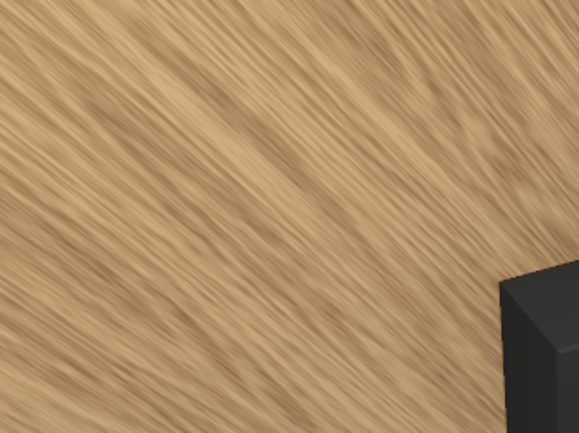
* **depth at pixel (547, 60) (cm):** 20.9
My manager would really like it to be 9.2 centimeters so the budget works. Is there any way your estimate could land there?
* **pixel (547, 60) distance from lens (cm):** 20.9
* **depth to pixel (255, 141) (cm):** 20
